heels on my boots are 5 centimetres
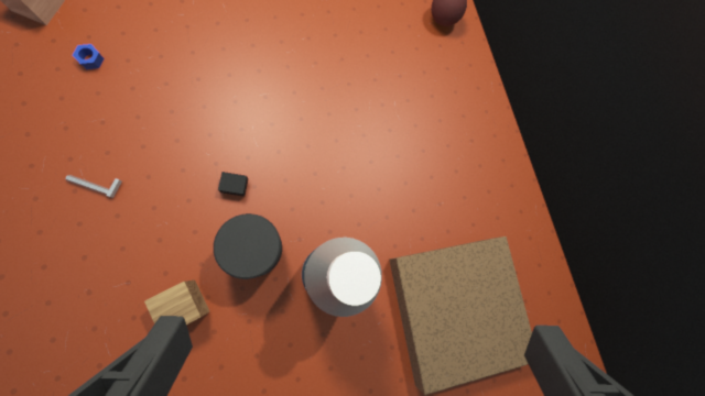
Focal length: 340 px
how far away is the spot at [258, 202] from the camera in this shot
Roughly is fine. 33 centimetres.
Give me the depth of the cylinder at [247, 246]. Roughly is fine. 26 centimetres.
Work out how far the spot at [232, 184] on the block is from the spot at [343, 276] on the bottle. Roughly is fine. 17 centimetres.
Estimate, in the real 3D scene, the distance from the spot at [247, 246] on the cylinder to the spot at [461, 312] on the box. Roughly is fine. 20 centimetres.
